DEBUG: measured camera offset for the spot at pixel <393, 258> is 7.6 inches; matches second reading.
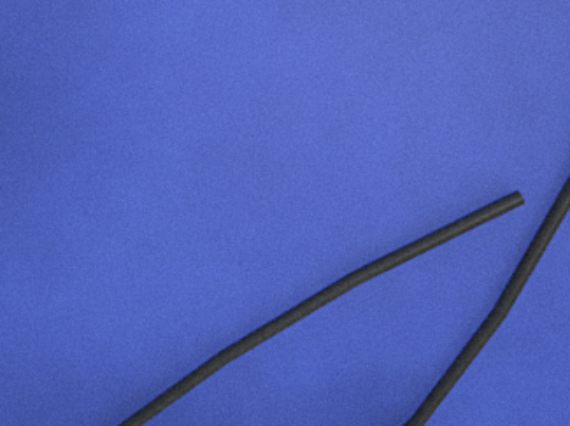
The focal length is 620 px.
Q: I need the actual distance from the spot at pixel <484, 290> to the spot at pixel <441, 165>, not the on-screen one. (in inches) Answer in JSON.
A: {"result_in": 1.7}
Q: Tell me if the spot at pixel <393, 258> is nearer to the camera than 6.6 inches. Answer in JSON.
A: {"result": false}
